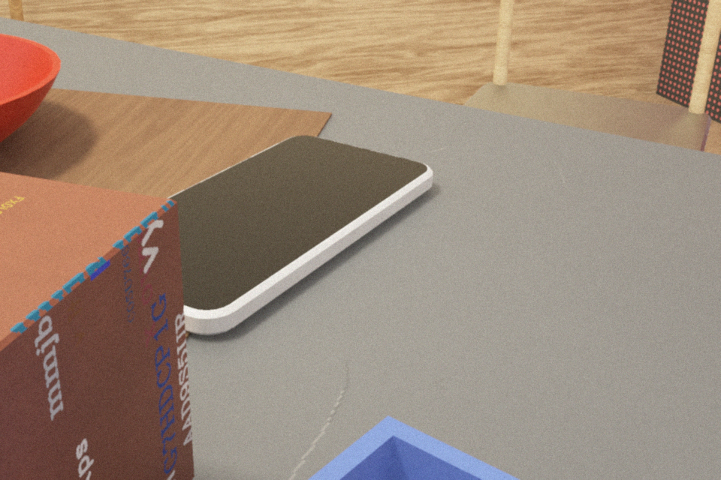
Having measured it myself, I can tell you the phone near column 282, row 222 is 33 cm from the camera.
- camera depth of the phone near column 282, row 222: 33 cm
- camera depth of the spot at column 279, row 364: 26.9 cm
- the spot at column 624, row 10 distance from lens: 324.2 cm
